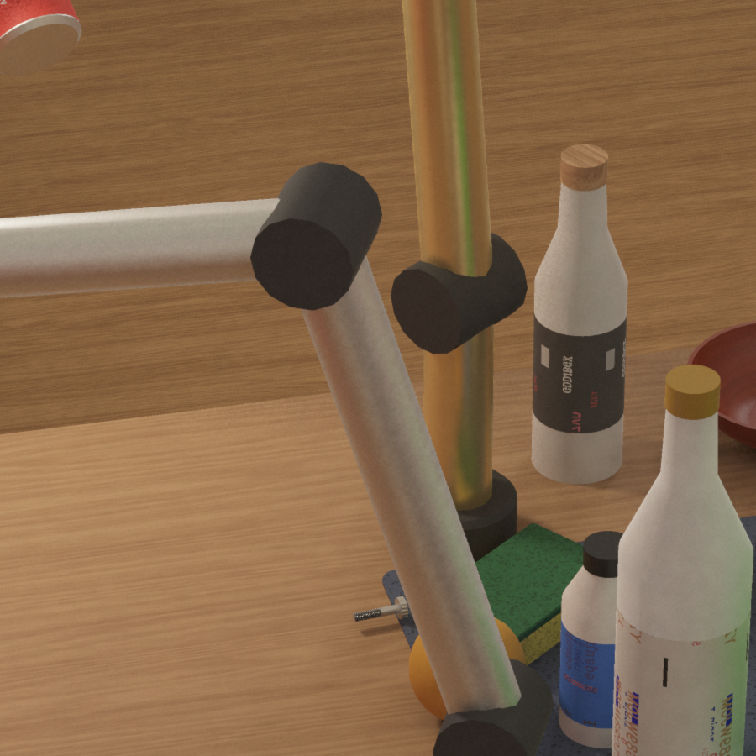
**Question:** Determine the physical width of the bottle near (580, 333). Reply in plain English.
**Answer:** It's about 0.06 m across.

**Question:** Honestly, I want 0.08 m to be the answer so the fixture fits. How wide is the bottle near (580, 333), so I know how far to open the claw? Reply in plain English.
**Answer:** I'd say 0.06 m.

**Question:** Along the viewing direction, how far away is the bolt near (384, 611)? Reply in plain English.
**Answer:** It's about 2.67 m away.

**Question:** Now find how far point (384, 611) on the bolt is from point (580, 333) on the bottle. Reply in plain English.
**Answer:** Around 0.23 m, point to point.

